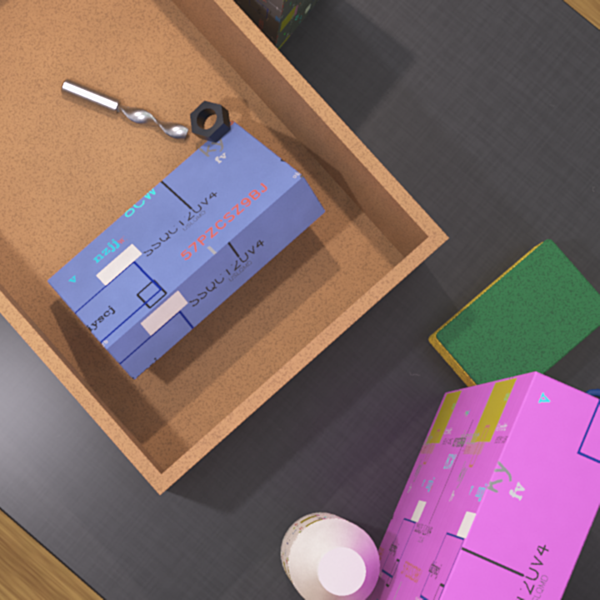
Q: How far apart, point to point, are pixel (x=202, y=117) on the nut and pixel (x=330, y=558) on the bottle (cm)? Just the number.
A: 34.7
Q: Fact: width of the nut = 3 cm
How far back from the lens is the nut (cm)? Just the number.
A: 116.2
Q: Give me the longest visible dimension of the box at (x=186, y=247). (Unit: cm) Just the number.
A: 19
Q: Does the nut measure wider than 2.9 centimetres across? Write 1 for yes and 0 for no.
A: 1
